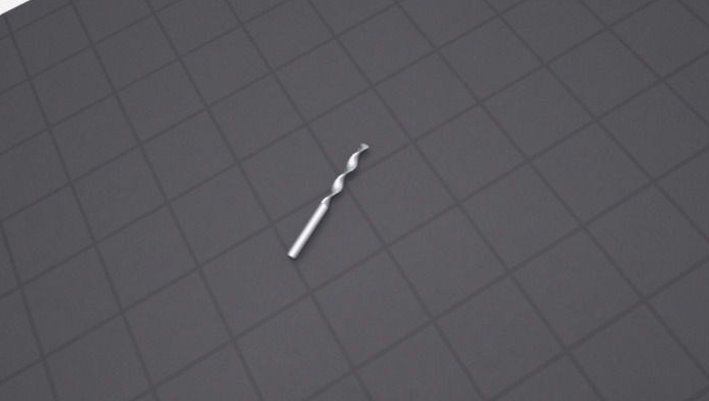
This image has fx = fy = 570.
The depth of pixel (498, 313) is 20.2 centimeters.
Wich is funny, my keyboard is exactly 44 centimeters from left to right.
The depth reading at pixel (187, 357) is 21.3 centimeters.
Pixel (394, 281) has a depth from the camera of 21.2 centimeters.
